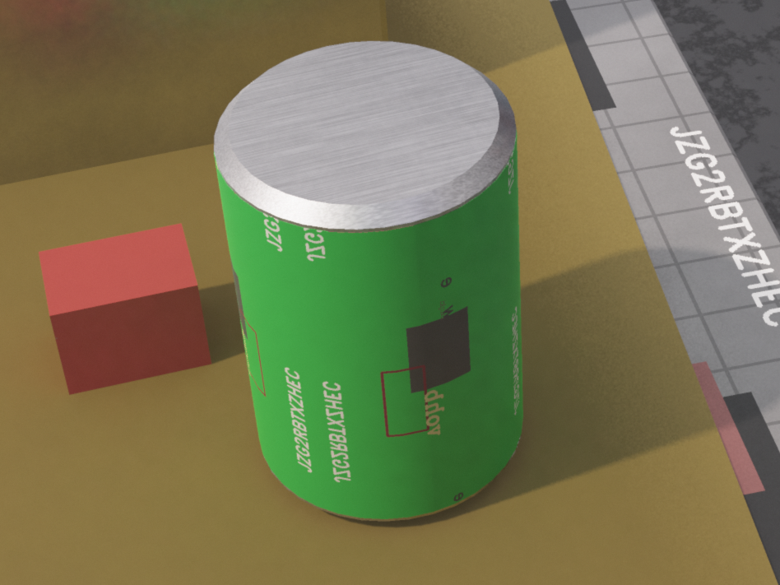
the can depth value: 17.6 inches
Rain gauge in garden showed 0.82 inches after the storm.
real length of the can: 5 inches
